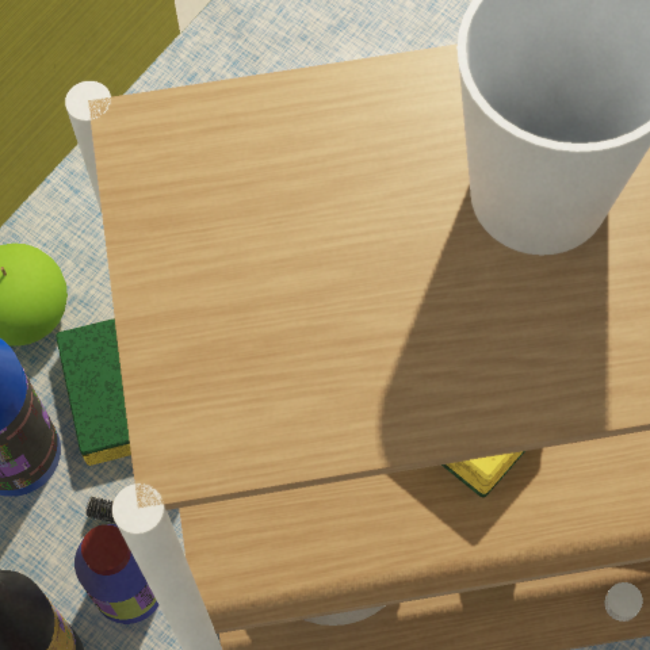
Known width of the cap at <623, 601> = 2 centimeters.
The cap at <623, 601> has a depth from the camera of 77.4 centimeters.
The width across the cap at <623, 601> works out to 2 centimeters.
